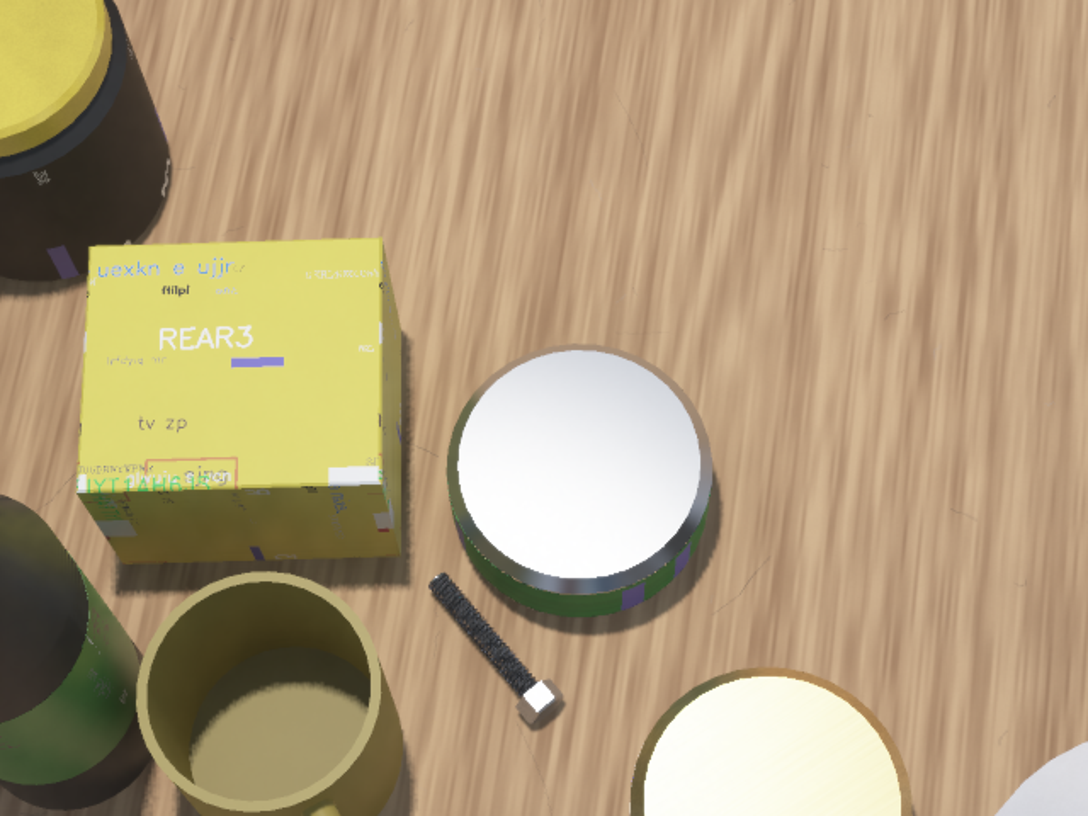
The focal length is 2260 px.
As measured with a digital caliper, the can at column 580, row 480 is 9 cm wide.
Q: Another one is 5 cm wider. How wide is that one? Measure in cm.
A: 14 cm
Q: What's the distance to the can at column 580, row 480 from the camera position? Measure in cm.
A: 76.9 cm
